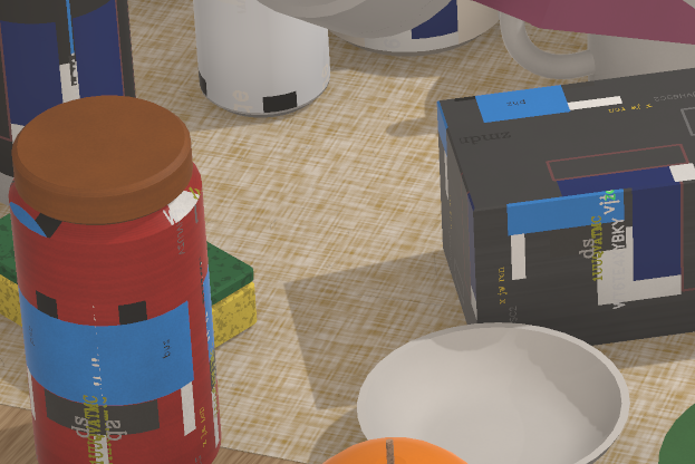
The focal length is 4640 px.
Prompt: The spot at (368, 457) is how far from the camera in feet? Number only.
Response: 5.1

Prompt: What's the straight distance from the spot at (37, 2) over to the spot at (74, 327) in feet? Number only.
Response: 0.6

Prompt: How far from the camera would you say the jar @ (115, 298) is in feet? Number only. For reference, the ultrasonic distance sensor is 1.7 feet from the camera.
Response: 5.3

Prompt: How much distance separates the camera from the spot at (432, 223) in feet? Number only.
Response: 5.9

